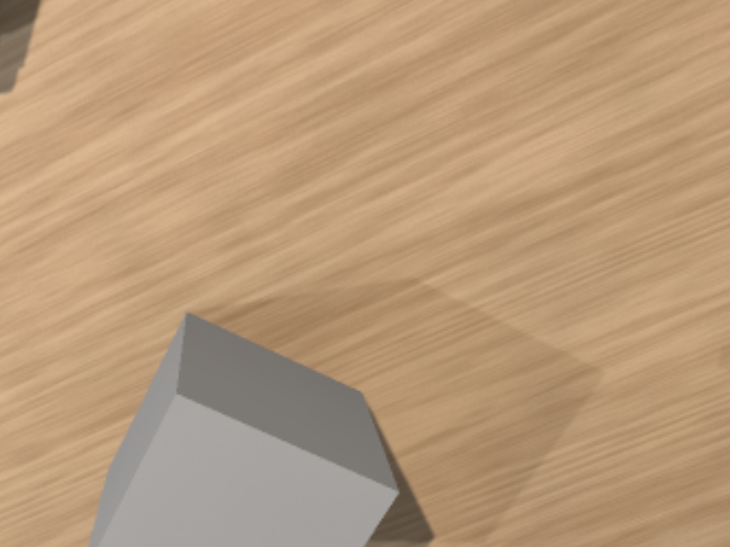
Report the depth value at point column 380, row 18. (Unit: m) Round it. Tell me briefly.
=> 0.22 m from the camera.
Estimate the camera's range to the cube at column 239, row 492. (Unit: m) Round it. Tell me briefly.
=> Somewhere near 0.19 m.
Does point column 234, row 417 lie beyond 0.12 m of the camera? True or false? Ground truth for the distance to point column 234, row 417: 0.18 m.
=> True
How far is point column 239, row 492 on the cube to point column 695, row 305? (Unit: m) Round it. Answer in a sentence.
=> It comes to 0.14 m.
